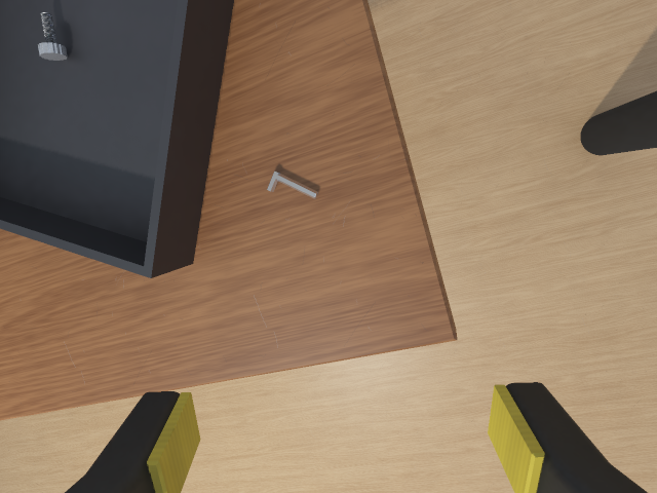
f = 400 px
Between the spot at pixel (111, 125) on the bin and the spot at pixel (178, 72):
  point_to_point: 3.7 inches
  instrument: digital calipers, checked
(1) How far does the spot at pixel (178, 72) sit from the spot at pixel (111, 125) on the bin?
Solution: 3.7 inches
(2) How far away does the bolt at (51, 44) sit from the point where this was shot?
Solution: 10.3 inches
